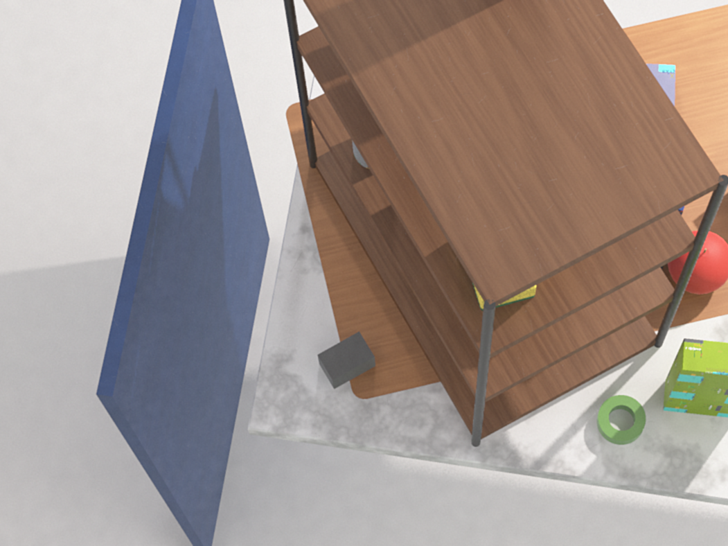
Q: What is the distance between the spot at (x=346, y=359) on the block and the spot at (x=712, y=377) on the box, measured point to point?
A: approximately 0.44 m
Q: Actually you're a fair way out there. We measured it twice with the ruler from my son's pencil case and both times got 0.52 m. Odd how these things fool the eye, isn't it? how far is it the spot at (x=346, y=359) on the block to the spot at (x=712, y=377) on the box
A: 0.52 m
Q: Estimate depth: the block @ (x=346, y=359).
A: approximately 2.59 m
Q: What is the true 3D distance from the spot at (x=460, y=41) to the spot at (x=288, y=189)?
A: approximately 1.79 m
